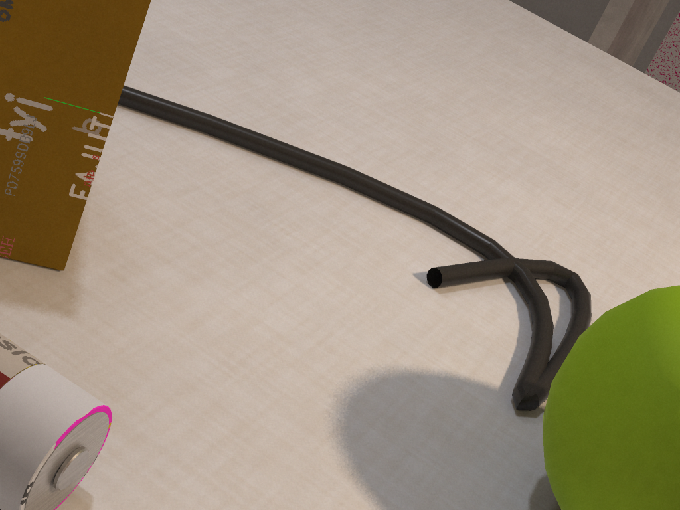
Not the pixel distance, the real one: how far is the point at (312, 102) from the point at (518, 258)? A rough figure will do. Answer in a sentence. They're about 11 centimeters apart.
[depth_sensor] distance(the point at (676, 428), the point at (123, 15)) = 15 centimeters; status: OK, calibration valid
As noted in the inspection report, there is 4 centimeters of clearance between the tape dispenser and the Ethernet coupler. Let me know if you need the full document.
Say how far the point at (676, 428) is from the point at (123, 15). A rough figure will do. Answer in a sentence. The answer is 15 centimeters.
